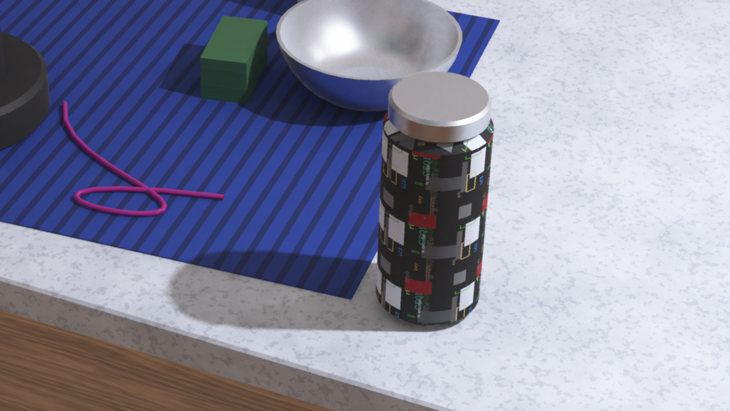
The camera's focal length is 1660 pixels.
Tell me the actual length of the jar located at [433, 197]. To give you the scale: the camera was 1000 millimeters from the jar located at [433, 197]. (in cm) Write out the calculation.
Distance from the camera = 100.0 cm (as stated)
Edge pixels: (429, 325), (440, 71)
Size in the image = √((440 - 429)² + (325 - 71)²) = 254 px
Actual size = distance from the camera · size in the image / focal length = 100.0 · 254 / 1660 = 15.3 cm
